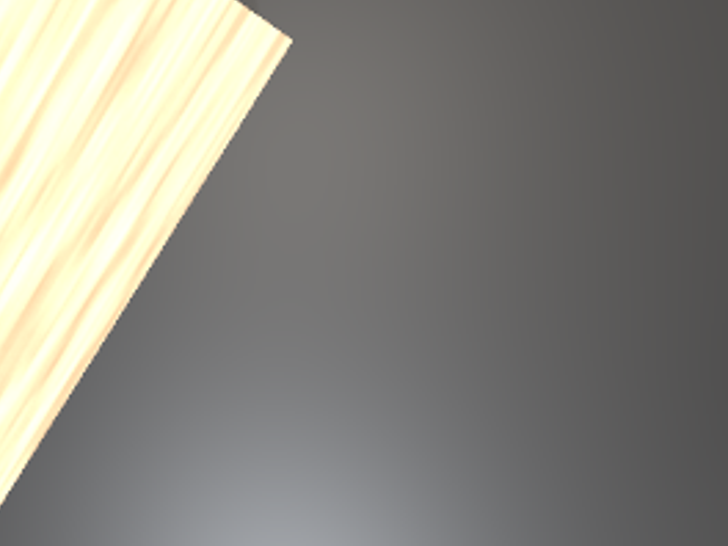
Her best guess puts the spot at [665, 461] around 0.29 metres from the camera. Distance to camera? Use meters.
0.209 metres

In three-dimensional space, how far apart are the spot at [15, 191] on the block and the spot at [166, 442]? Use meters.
0.073 metres

